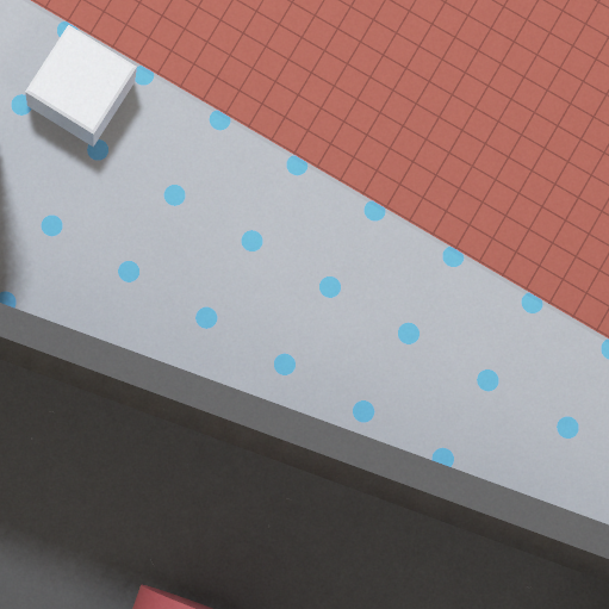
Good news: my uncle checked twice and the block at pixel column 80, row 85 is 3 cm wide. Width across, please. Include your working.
True span ≈ 3.0 cm (given)
So the width is 3.0 cm.
